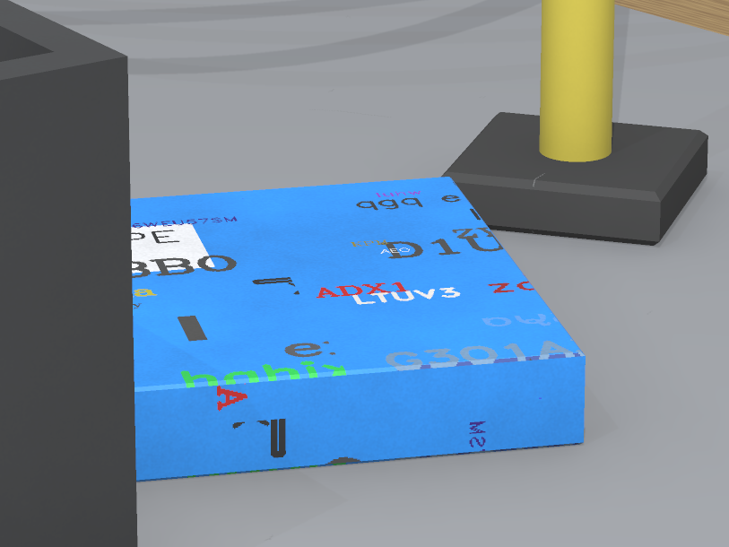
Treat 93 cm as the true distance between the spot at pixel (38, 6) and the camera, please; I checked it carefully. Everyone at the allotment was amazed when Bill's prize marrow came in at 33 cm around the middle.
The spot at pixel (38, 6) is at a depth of 93 cm.
